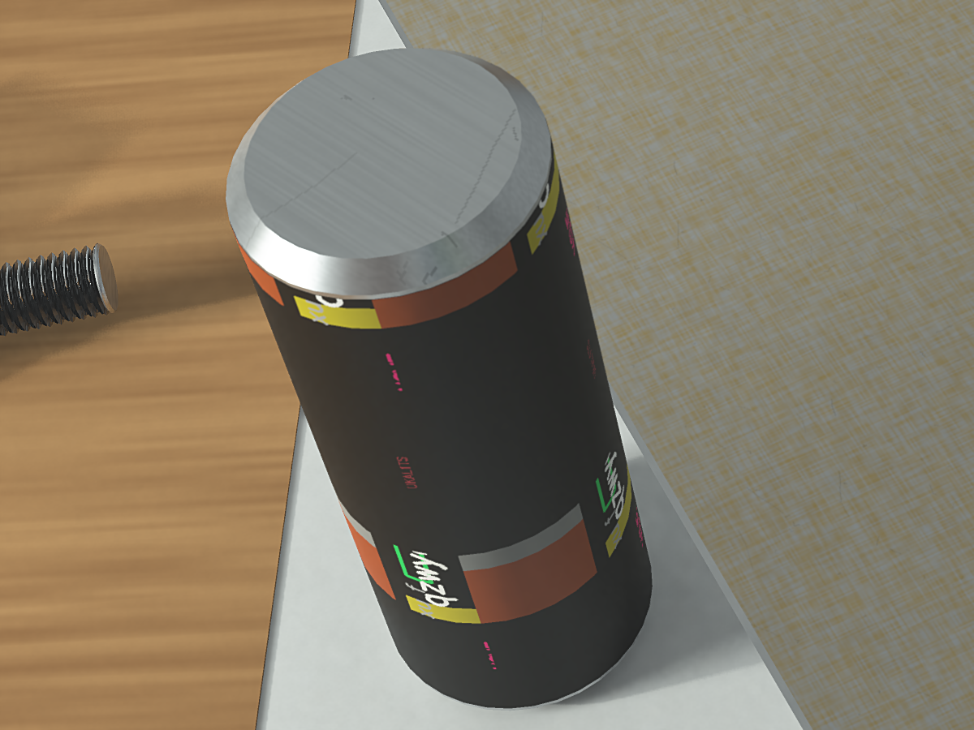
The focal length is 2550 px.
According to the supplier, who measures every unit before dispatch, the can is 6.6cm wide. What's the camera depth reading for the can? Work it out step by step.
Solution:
Physical size = 6.6 cm (given)
Opposite edges: (312, 435), (594, 324)
Apparent size = √((594 - 312)² + (435 - 324)²) = 303 px
Distance from the camera = focal length × physical size / apparent size = 2550 × 6.6 / 303 = 55.5 cm
